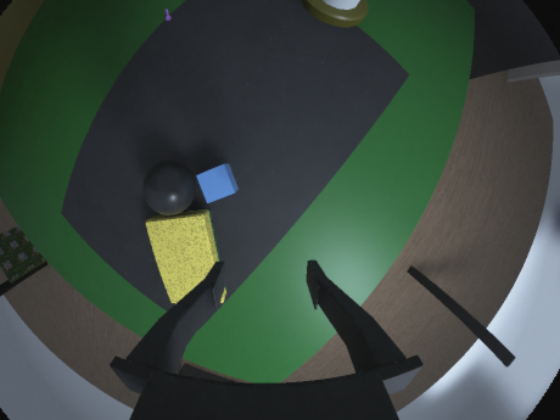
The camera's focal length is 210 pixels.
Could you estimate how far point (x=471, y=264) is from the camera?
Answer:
It's 1360 millimeters away.
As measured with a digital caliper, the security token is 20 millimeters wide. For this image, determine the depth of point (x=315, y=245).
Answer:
I'd say 247 millimeters.
